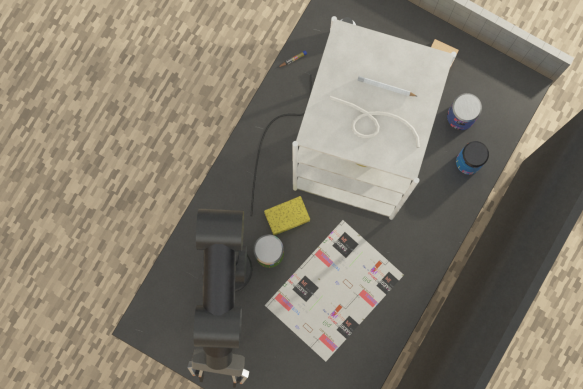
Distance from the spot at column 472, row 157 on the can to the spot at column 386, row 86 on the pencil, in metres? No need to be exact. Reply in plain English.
It comes to 0.6 meters.

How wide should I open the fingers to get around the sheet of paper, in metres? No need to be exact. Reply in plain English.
0.2 meters, roughly.

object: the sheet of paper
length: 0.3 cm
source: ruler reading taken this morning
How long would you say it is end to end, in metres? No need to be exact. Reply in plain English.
That 0.3 cm doesn't fit this picture. I'd estimate 0.3 meters.

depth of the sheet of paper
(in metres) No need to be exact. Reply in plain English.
2.9 meters, roughly.

